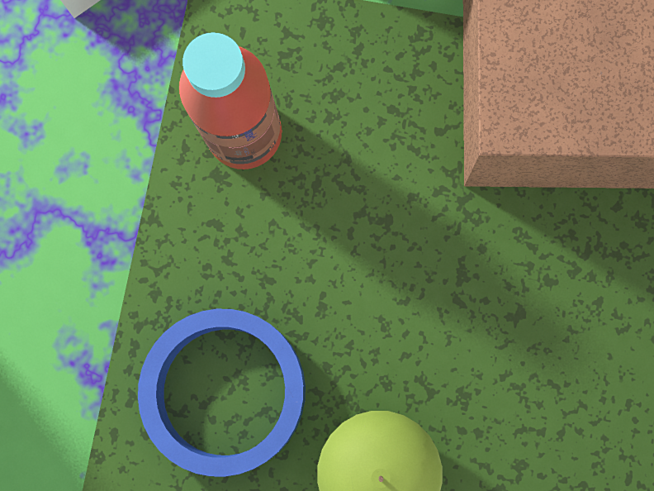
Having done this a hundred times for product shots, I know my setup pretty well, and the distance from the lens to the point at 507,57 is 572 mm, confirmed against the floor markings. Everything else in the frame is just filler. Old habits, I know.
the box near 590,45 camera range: 571 mm
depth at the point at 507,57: 572 mm
